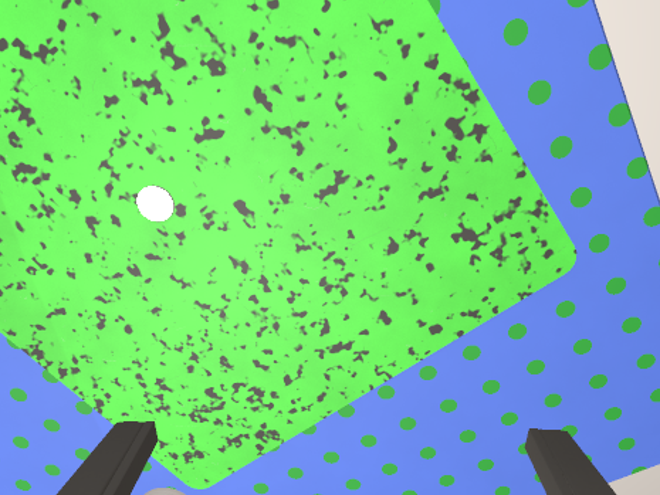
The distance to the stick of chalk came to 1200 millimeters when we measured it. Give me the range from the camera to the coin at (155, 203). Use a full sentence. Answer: The coin at (155, 203) sits 300 millimeters from the camera.
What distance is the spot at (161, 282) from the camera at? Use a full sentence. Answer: The range from the camera to the spot at (161, 282) is 322 millimeters.
